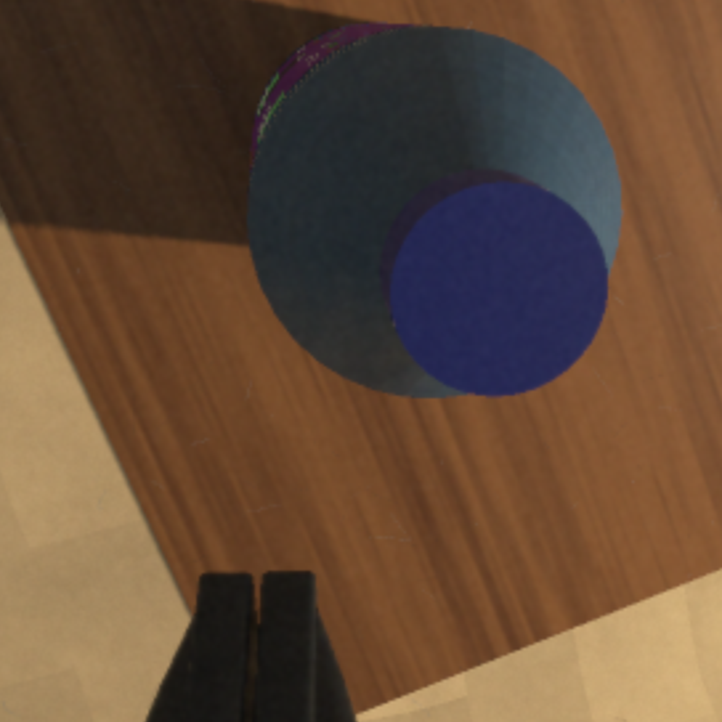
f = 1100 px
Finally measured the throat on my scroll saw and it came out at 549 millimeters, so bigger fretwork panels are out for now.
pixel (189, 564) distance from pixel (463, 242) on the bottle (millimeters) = 234
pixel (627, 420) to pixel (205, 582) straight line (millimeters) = 256
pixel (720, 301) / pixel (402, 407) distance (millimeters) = 105
